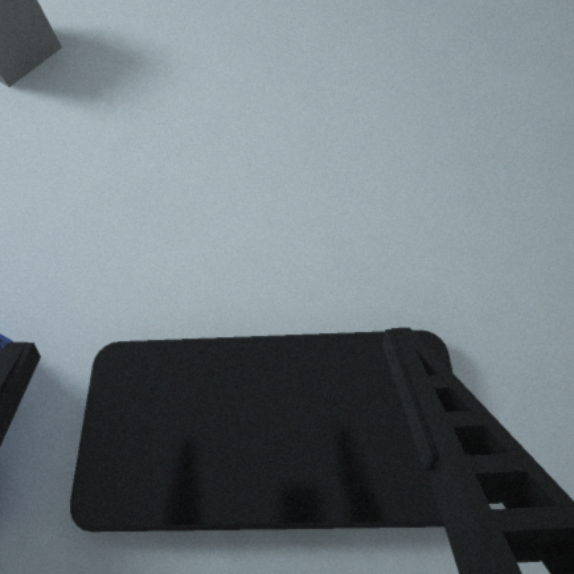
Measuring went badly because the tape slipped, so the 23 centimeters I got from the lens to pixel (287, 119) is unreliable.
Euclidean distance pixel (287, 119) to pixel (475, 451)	22 centimeters
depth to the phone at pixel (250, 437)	18 centimeters
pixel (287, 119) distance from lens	27 centimeters
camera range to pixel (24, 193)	25 centimeters
